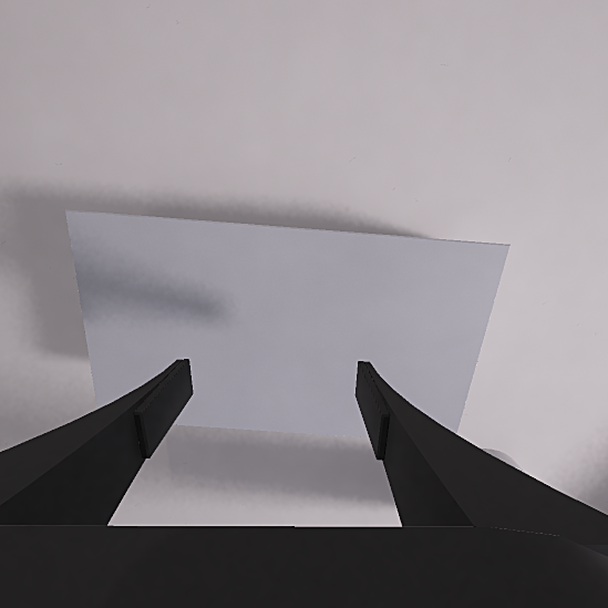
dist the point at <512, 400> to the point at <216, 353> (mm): 263
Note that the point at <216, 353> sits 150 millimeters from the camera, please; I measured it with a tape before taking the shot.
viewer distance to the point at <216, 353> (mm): 150
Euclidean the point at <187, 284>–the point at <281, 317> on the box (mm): 55
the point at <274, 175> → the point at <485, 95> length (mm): 152
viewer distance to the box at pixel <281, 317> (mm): 144
